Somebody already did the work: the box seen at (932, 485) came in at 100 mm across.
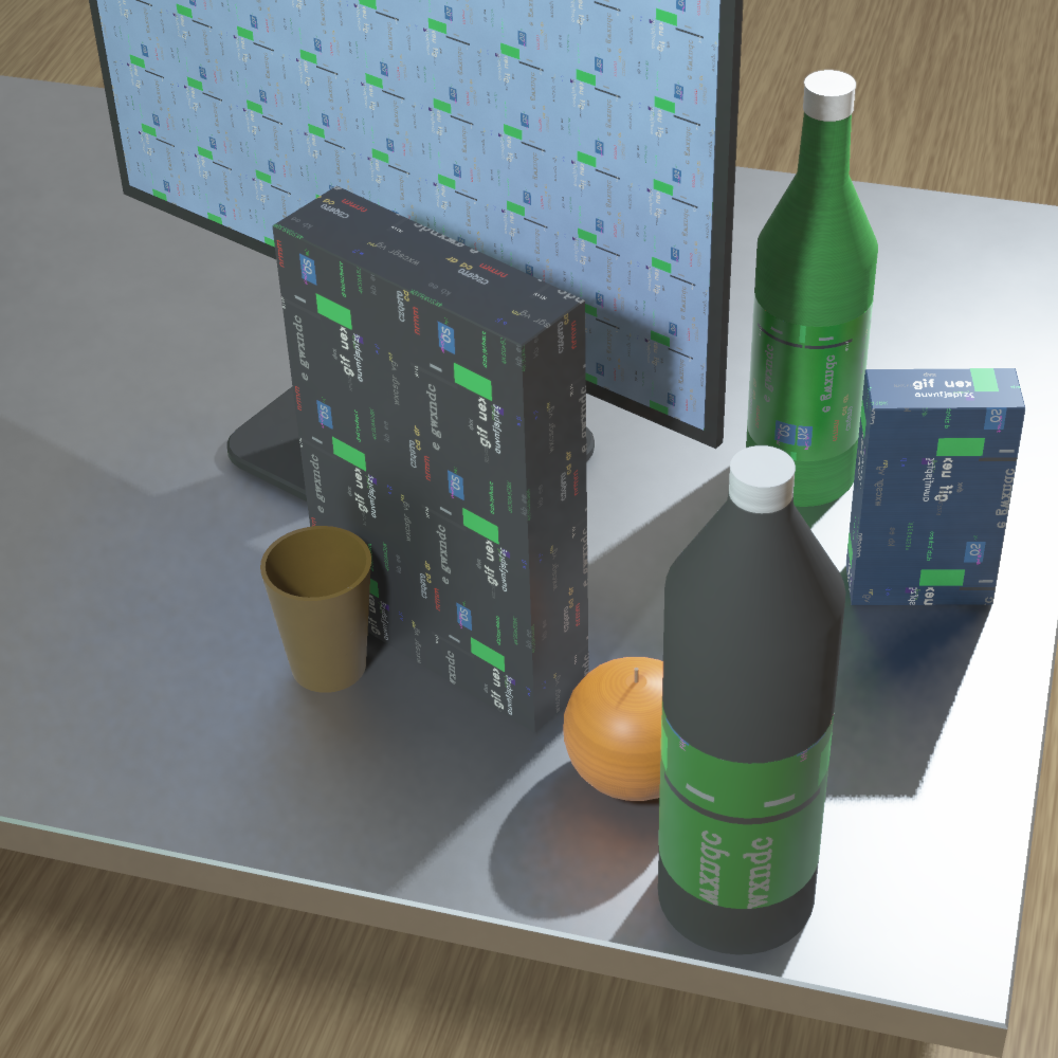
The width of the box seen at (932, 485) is 100 mm.
